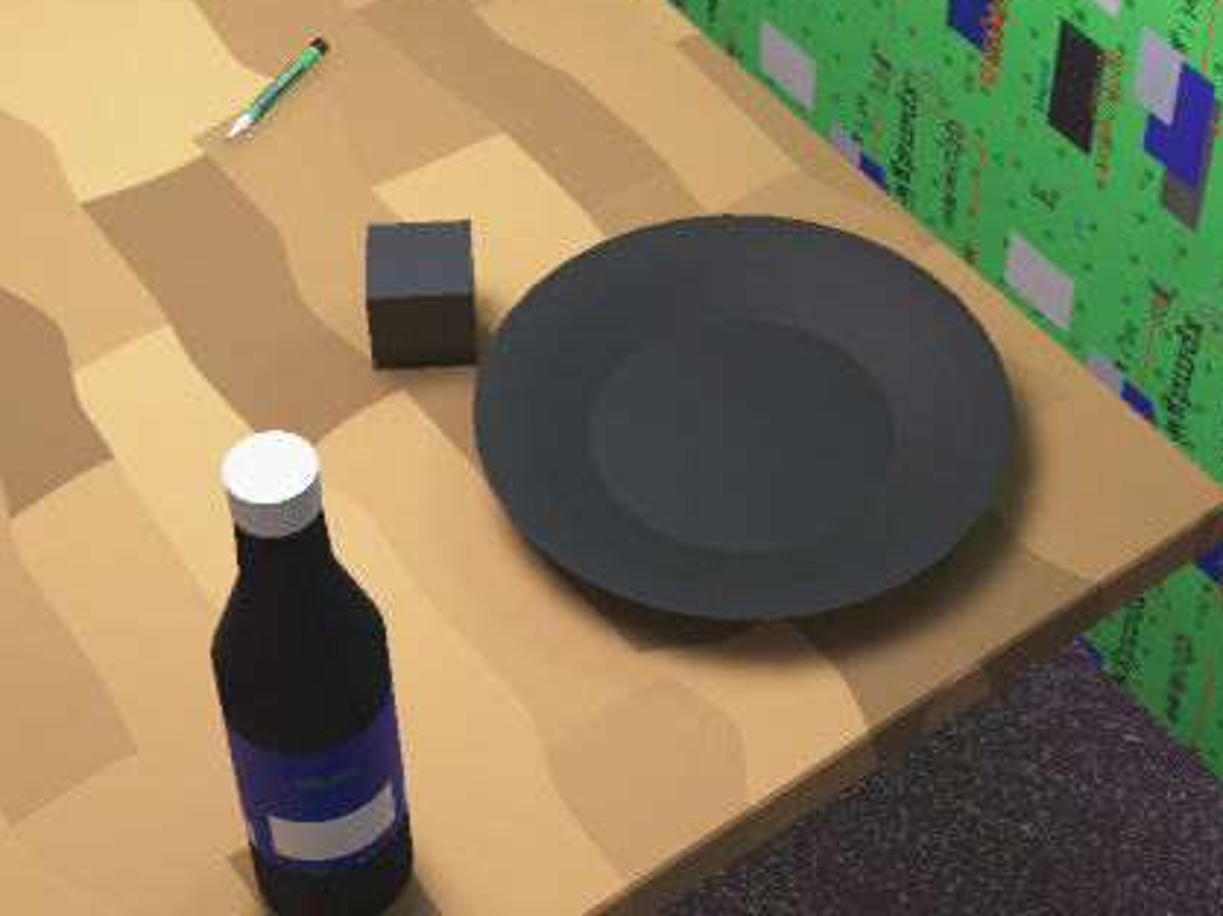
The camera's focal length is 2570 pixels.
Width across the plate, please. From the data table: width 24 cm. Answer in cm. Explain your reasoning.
Actual span: about 24.0 cm, as given
No estimate is needed, so the answer is 24.0 cm.
